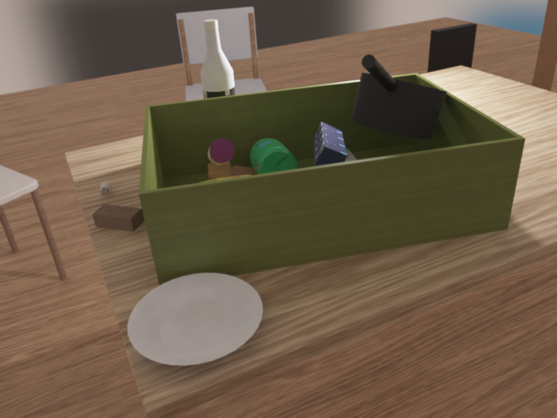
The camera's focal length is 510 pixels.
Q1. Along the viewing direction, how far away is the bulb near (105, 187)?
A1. Around 1.092 metres

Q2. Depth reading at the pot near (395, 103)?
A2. Around 0.95 metres

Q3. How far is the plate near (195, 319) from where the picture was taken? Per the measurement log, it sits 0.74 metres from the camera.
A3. 0.74 metres

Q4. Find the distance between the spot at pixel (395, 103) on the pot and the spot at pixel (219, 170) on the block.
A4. Around 0.376 metres

